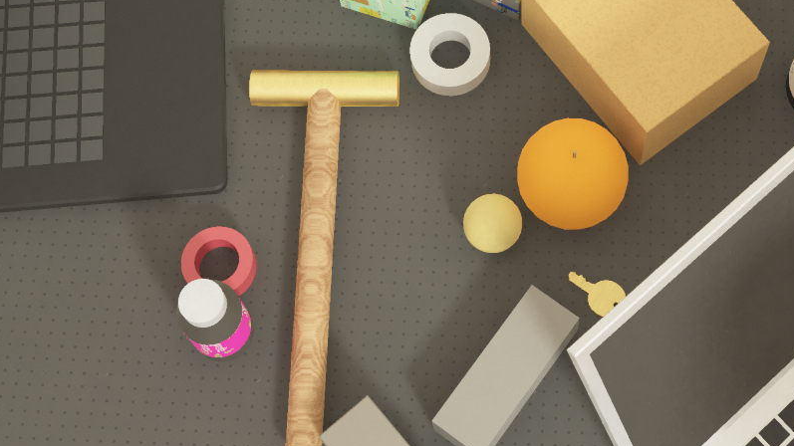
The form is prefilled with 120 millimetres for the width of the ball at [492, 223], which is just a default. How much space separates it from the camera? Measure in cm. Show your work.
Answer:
Actual size ≈ 4.1 cm
Edge pixels: (463, 223), (521, 223)
Apparent size = 521 - 463 = 58 px
Focal length ≈ 1580 px
Depth = focal length × actual size / apparent size = 1580 × 4.1 / 58 = 111.7 cm
